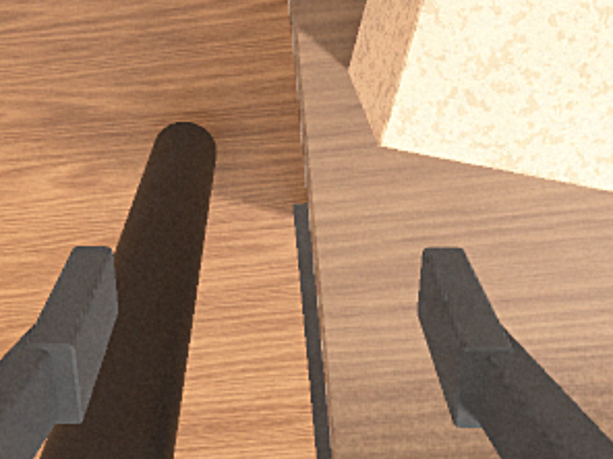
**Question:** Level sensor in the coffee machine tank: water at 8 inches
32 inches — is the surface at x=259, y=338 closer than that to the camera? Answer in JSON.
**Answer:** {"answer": false}

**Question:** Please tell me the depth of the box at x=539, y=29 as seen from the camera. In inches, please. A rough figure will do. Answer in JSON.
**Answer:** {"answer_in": 8}

